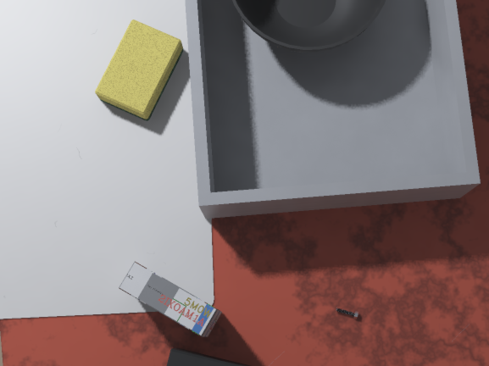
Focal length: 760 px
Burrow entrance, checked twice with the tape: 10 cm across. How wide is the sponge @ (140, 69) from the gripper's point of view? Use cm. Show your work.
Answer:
Distance from the camera ≈ 77.0 cm
Edges: (112, 56), (166, 83)
Size in pixels = √((166 − 112)² + (83 − 56)²) = 60 px
True size = distance from the camera × size in pixels ÷ focal length = 77.0 × 60 ÷ 760 = 6.1 cm
